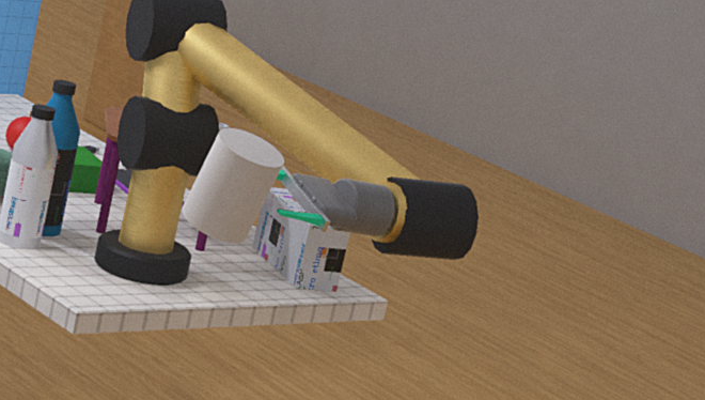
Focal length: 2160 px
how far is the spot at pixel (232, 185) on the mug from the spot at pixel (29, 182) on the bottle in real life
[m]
approximately 0.43 meters
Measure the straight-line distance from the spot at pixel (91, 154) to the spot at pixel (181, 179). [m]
approximately 0.43 meters
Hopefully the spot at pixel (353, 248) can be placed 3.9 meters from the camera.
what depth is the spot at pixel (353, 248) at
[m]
approximately 5.54 meters
